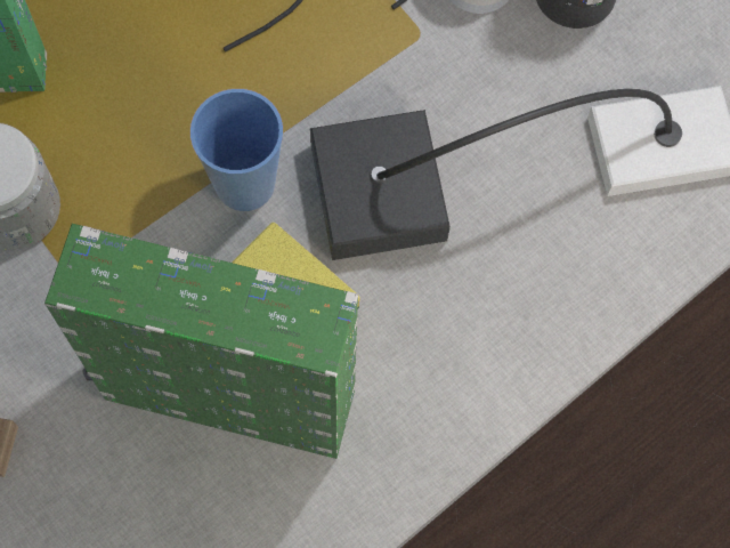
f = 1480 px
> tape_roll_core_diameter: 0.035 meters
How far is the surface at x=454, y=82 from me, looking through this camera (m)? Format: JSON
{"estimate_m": 1.338}
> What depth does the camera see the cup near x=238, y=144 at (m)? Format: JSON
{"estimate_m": 1.285}
